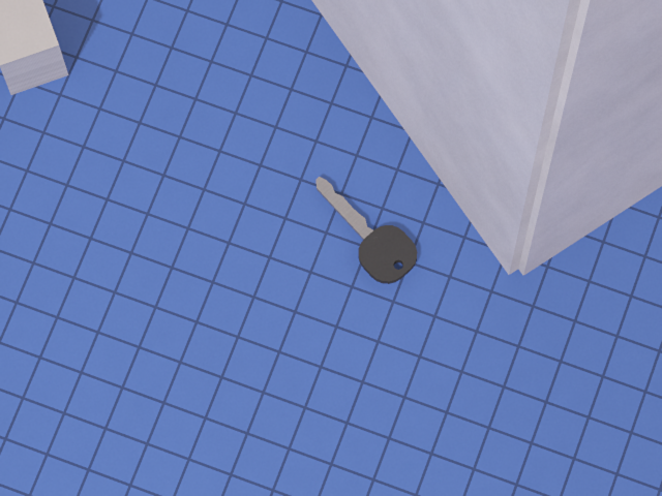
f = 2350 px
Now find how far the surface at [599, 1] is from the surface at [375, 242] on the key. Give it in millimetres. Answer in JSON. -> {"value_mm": 280}
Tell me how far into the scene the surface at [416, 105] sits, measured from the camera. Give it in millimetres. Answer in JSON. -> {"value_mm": 928}
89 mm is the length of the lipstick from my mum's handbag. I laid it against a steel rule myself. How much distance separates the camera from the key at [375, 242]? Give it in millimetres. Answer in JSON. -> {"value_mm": 953}
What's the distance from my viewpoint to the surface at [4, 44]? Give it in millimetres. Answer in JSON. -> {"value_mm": 948}
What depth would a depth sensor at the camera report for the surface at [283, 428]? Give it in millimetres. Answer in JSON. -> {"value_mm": 934}
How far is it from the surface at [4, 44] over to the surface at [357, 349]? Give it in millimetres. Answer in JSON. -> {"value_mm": 188}
